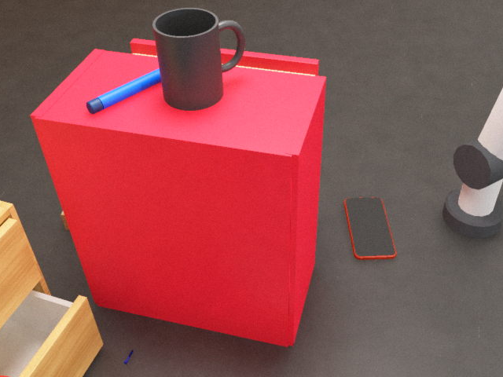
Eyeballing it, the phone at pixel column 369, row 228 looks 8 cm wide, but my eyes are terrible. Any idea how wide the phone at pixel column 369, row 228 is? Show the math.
Depth ≈ 101.1 cm
Edges: (350, 232), (388, 224)
Apparent size = sqrt((388 - 350)^2 + (232 - 224)^2) = 39 px
Focal length ≈ 580 px
Physical size = depth * apparent size / focal length = 101.1 * 39 / 580 = 6.8 cm
